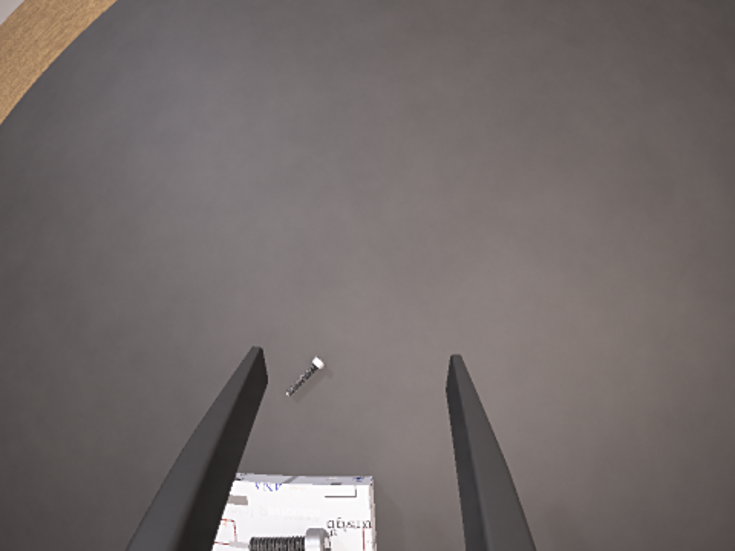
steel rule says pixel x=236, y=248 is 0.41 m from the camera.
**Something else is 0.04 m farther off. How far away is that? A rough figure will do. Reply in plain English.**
That would be 0.45 m.

